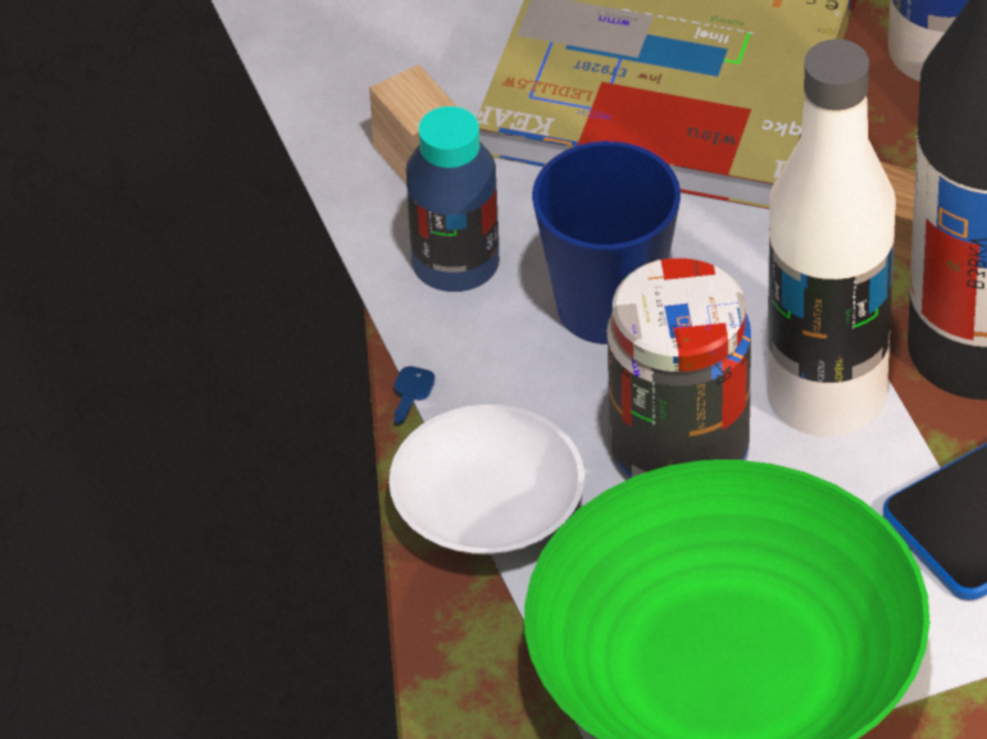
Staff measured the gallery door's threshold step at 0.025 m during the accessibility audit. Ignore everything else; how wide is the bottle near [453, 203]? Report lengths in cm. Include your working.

Depth ≈ 255.9 cm
Endpoints: (408, 201), (496, 197)
Size in the image = √((496 - 408)² + (201 - 197)²) = 88 px
Focal length ≈ 5120 px
Real size = depth × size in the image / focal length = 255.9 × 88 / 5120 = 4.4 cm
